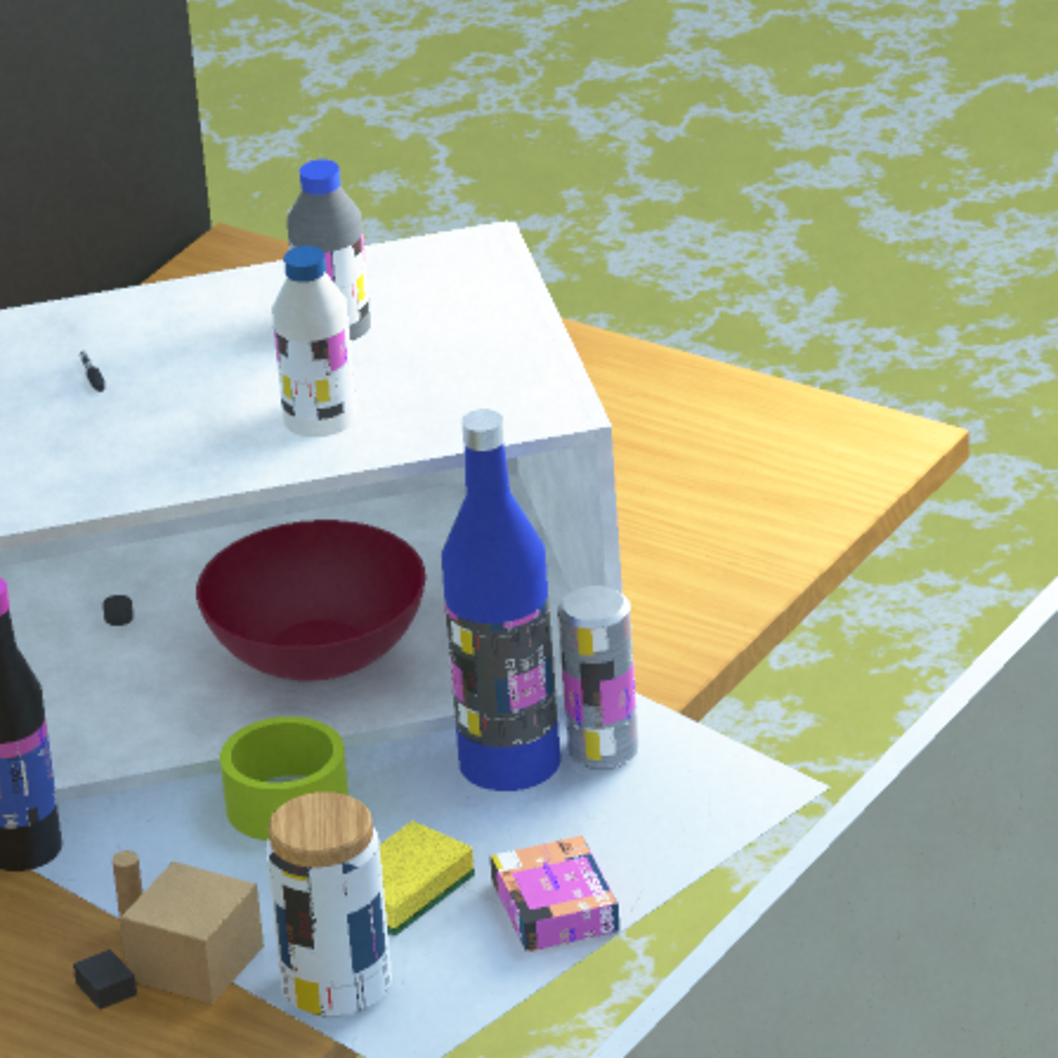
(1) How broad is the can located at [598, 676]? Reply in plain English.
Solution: Probably around 0.05 metres.
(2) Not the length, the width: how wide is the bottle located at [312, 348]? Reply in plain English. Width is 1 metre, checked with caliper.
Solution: Roughly 0.05 metres. The 1 metre figure must have the wrong number or unit.
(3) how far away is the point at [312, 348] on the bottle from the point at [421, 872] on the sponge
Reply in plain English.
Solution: 0.39 metres or so.
